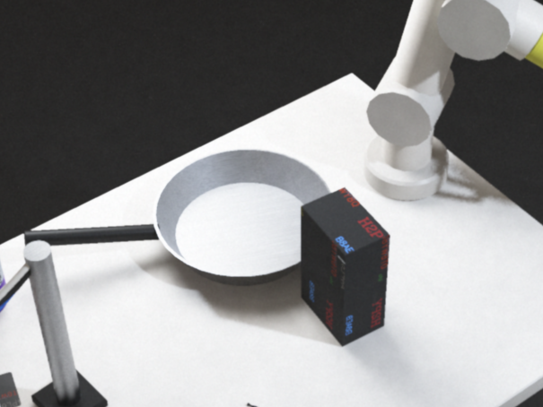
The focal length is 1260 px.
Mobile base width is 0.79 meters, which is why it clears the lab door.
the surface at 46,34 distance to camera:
3.41 meters
